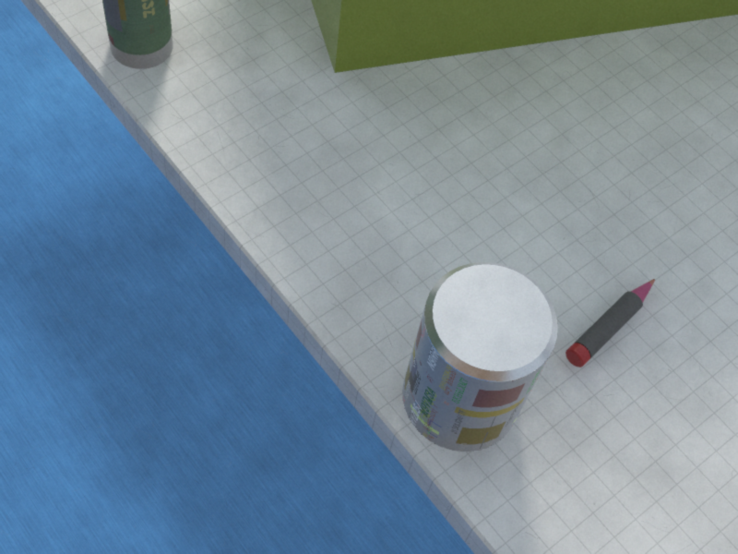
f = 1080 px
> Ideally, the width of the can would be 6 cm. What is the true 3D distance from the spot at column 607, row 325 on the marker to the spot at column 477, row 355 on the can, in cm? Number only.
16
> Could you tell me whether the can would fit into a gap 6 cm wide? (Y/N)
N
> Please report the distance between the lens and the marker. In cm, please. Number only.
70
